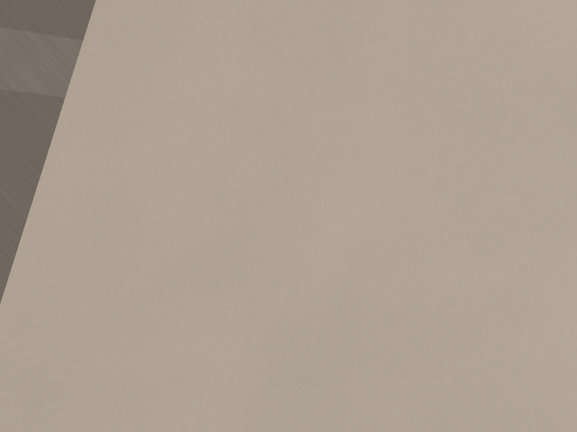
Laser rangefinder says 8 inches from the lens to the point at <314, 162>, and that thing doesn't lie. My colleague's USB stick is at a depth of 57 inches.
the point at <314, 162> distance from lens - 8 inches
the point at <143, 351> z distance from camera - 8 inches
